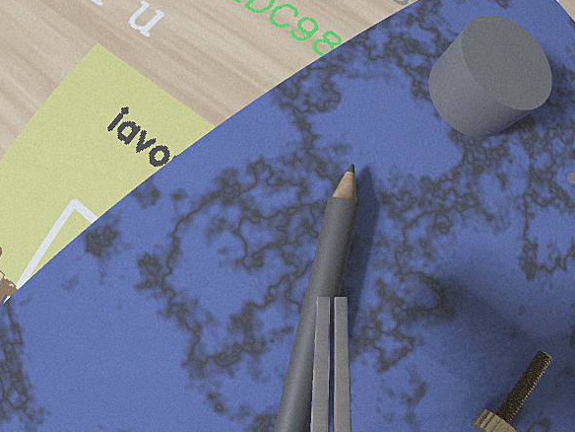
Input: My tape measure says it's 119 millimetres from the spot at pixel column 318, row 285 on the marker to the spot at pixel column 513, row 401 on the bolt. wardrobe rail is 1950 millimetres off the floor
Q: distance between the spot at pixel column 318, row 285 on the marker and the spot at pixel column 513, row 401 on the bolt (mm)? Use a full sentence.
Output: The 3D distance between the spot at pixel column 318, row 285 on the marker and the spot at pixel column 513, row 401 on the bolt comes to 119 millimetres.
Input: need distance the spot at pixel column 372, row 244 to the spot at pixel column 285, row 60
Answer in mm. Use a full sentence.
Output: A straight line from the spot at pixel column 372, row 244 to the spot at pixel column 285, row 60 would be 107 millimetres long.
